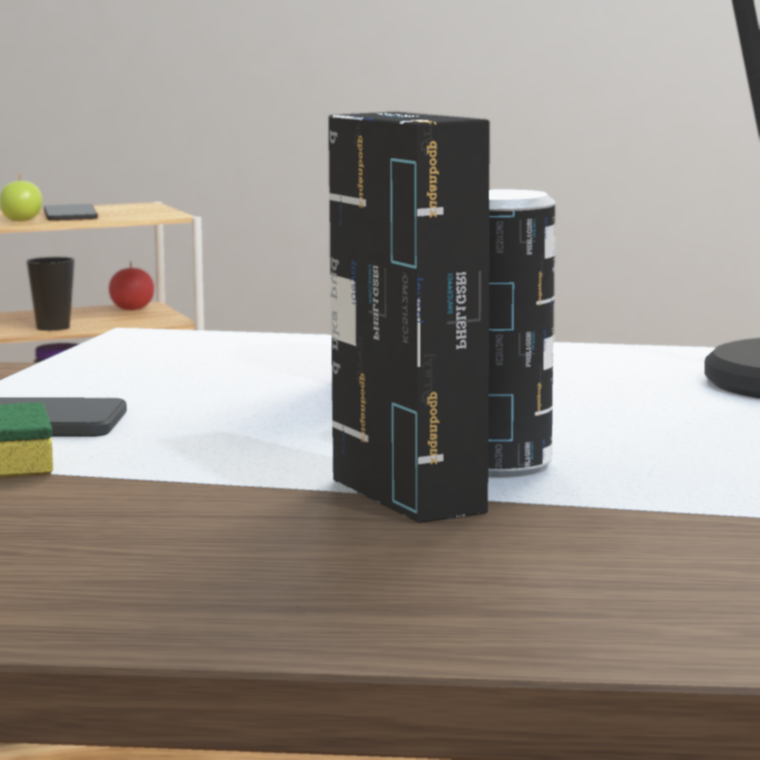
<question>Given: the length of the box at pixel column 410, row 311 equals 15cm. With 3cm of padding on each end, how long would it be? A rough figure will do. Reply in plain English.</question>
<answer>That comes to 21cm.</answer>
